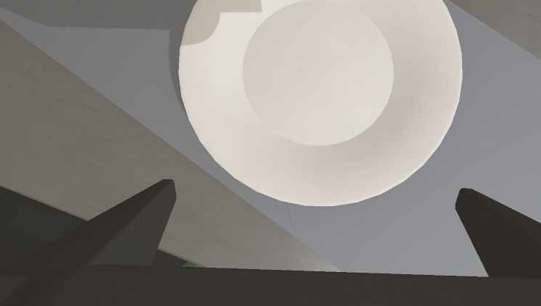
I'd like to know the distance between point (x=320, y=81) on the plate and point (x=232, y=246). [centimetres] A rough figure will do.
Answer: 14 centimeters
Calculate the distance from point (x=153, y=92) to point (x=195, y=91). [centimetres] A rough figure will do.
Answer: 4 centimeters
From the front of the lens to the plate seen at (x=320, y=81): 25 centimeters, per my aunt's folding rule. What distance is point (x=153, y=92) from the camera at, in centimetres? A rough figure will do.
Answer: 26 centimeters
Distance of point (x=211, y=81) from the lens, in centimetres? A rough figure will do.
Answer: 25 centimeters
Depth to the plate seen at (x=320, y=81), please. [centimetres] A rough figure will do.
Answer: 25 centimeters
